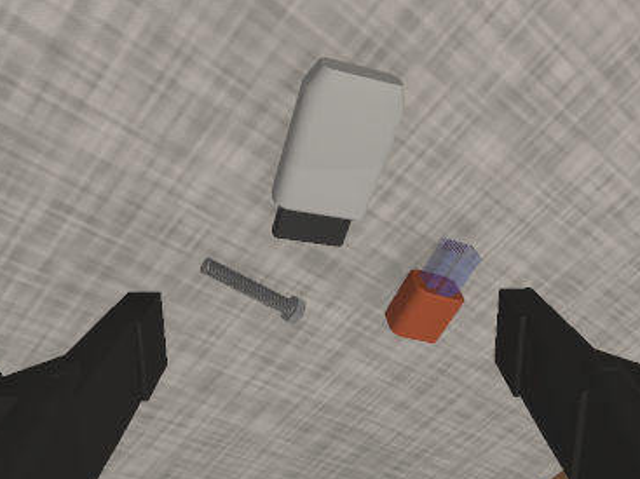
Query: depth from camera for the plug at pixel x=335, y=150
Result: roughly 138 millimetres
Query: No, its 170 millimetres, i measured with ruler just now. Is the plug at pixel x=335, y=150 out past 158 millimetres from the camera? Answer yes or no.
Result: yes
